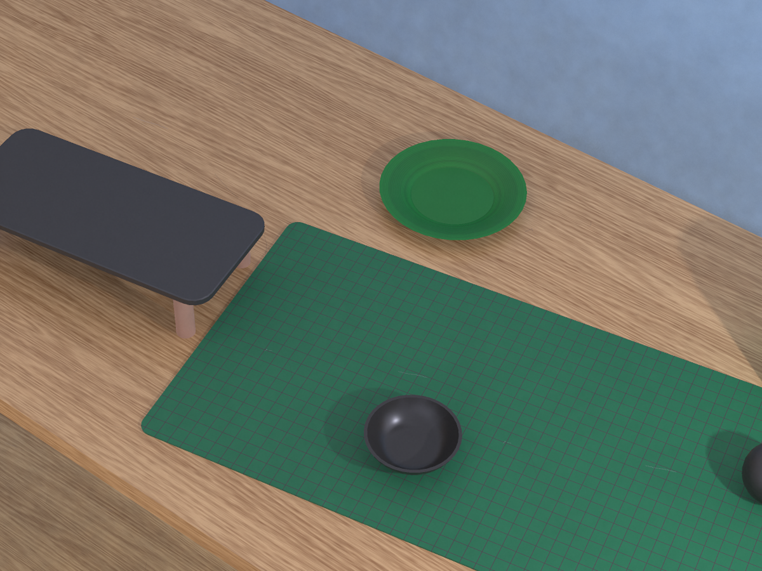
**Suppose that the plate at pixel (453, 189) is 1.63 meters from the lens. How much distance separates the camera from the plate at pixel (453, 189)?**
It's 1.63 meters, as stated.

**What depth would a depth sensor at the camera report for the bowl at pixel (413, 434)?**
The depth is 1.41 meters.

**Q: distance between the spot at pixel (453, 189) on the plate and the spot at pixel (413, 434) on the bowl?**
0.33 meters

